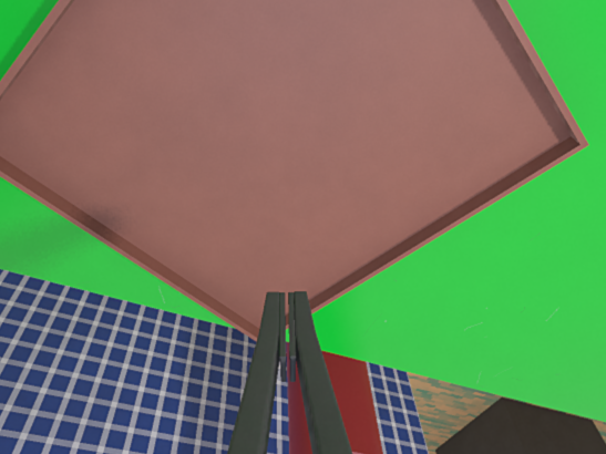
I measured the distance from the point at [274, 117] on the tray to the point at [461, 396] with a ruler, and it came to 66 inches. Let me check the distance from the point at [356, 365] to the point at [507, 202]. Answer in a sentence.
It comes to 10.8 inches.
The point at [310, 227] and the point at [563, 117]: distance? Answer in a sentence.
It comes to 5.3 inches.
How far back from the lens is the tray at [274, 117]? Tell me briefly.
8.6 inches.
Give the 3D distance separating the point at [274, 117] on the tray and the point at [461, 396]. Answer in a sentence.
That's given as 66 inches.
